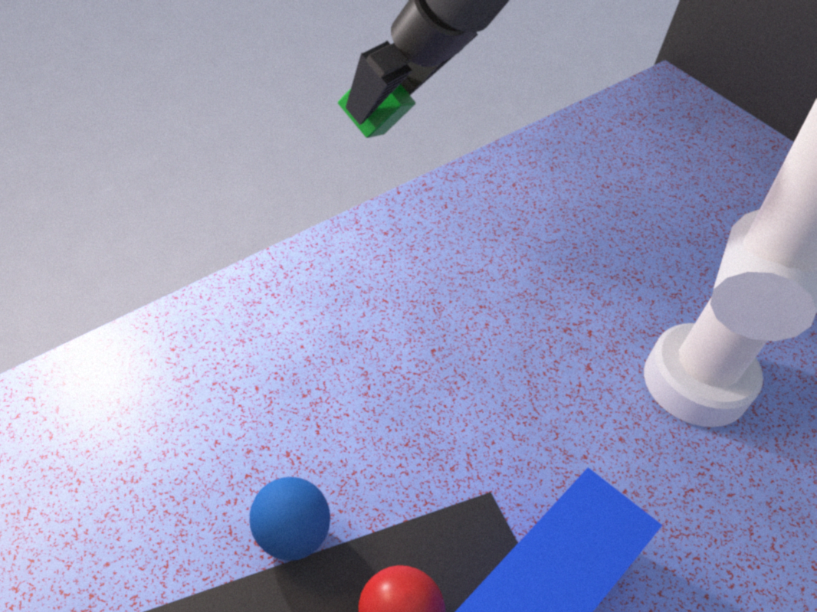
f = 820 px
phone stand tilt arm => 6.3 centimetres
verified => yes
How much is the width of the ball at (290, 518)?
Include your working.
Depth: about 55.8 cm
Endpoints: (260, 489), (318, 547)
Size in the image = sqrt((318 - 260)^2 + (547 - 489)^2) = 82 px
Real size = depth * size in the image / focal length = 55.8 * 82 / 820 = 5.6 cm
